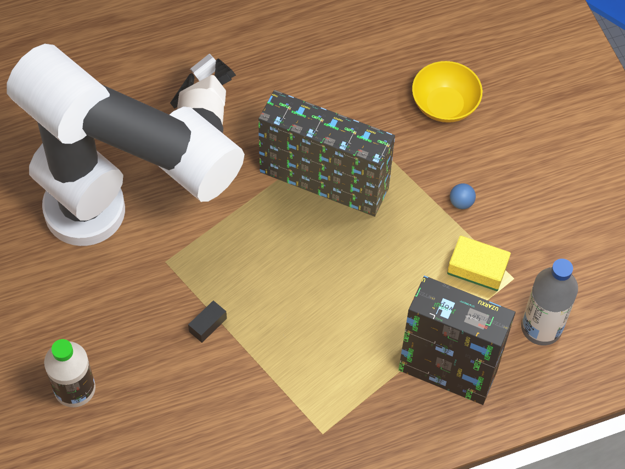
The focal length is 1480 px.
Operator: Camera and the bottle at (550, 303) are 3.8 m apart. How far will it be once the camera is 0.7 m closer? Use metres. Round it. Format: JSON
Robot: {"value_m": 3.1}
